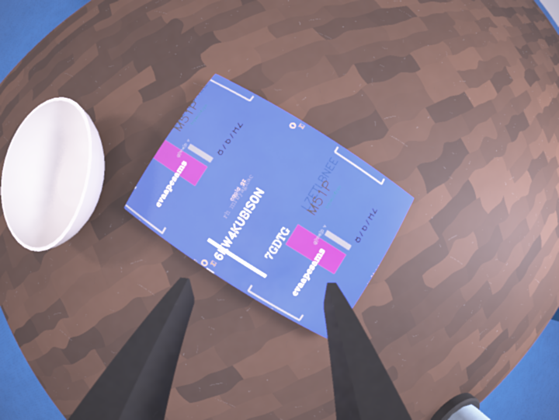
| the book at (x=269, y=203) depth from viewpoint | 0.22 m |
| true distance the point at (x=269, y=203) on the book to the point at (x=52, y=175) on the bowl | 0.26 m |
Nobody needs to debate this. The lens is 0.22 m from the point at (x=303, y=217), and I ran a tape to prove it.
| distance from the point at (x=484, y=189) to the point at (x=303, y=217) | 0.239 m |
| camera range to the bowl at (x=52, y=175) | 0.217 m |
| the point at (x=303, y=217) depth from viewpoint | 0.22 m |
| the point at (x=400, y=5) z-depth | 0.26 m |
